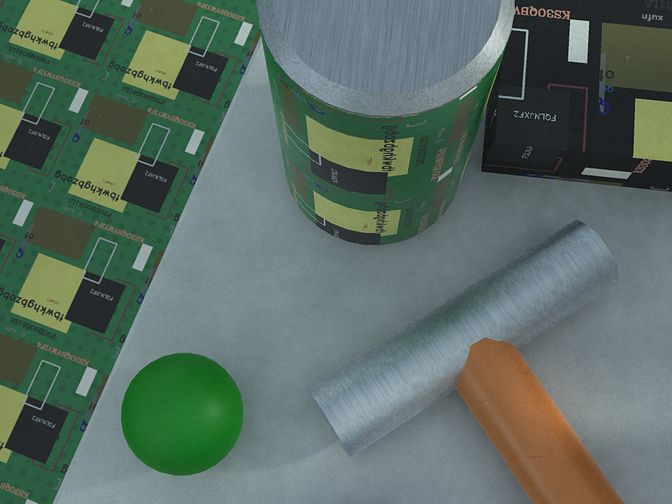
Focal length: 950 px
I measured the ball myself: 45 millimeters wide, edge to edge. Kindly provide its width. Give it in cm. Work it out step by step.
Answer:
Actual size = 4.5 cm (from the question)
So the width is 4.5 cm.
